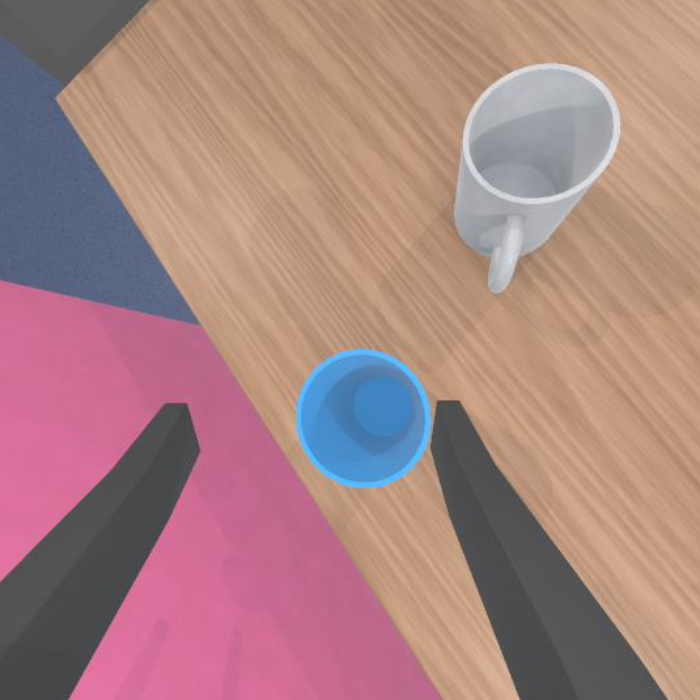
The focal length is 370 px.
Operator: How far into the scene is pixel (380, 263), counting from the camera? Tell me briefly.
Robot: About 29.7 cm.
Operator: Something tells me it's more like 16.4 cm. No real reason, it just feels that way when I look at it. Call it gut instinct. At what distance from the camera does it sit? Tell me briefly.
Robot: I'd estimate 29.7 cm.
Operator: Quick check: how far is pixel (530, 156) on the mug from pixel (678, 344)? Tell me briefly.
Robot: It's about 16.4 cm.
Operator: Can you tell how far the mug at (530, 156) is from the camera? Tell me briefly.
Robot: 26.3 cm or so.
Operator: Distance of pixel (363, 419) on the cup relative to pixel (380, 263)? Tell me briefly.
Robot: I get 12.5 cm.
